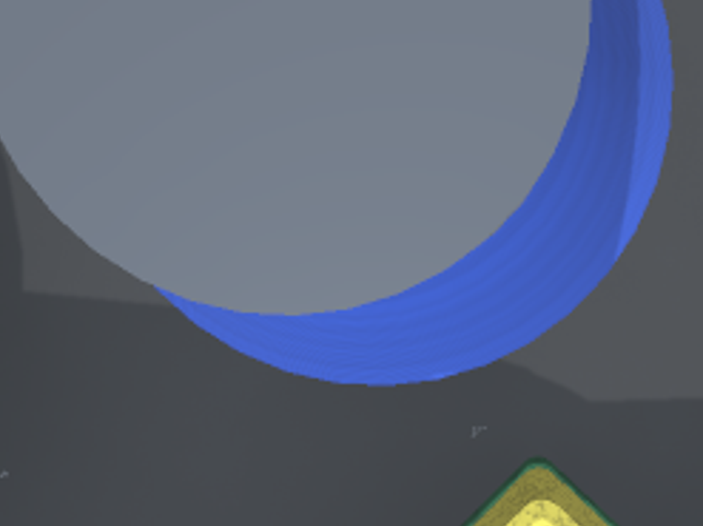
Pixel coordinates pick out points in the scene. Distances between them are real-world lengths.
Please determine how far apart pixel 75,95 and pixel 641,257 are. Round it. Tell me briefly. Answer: Around 11 centimetres, point to point.
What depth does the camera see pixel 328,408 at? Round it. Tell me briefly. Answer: 15 centimetres from the camera.
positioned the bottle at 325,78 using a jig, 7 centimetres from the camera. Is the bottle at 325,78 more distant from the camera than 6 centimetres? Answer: Yes.
